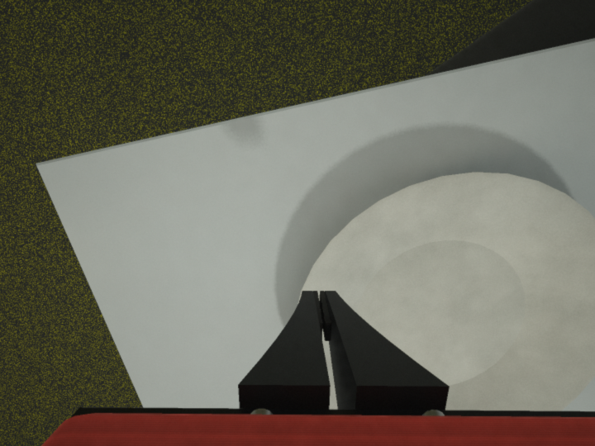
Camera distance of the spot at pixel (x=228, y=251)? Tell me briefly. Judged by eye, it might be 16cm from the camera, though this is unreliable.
17.7cm or so.
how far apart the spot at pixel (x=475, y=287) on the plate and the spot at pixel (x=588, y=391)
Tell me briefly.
It comes to 14.9cm.
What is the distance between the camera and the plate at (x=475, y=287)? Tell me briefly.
Around 17.7cm.
